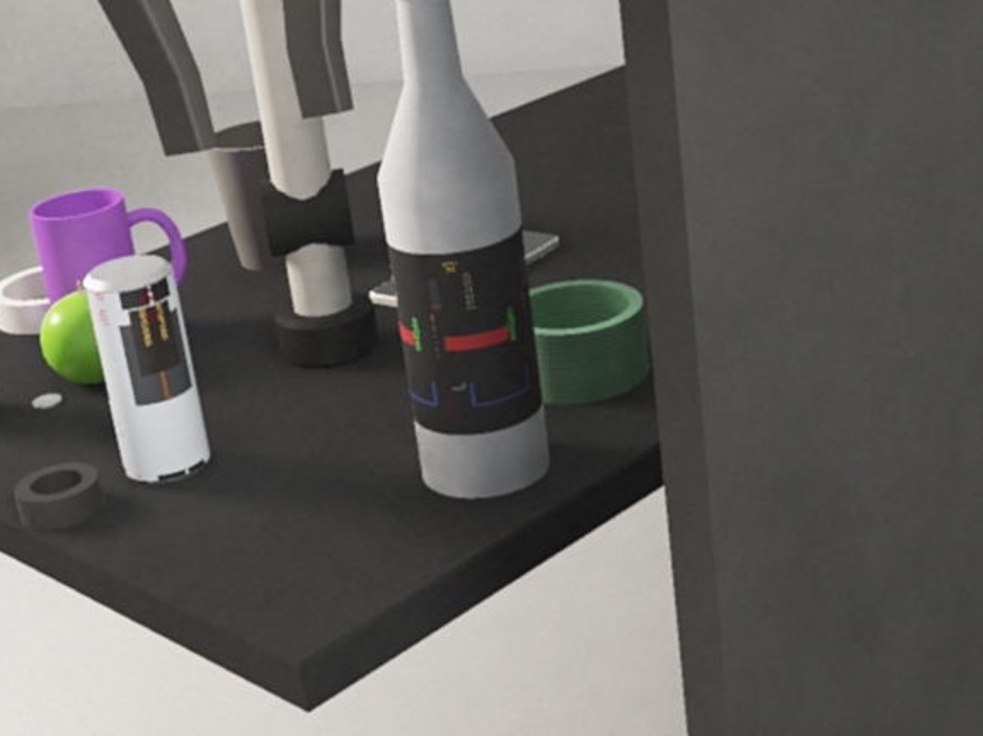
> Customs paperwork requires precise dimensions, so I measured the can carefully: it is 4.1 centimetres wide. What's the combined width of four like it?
16.4 centimetres.
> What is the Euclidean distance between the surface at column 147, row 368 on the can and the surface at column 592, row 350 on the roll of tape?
22.2 centimetres.
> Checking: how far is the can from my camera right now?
84.6 centimetres.
